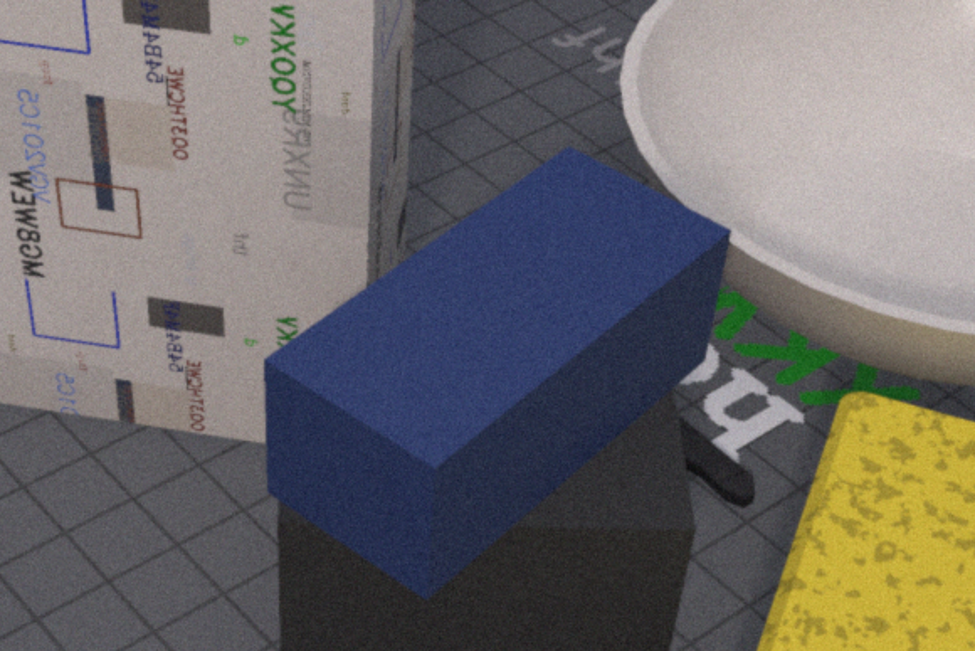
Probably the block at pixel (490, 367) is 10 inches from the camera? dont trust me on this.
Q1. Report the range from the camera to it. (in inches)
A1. About 9.6 inches

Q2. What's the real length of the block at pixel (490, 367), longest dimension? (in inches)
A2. About 2.8 inches

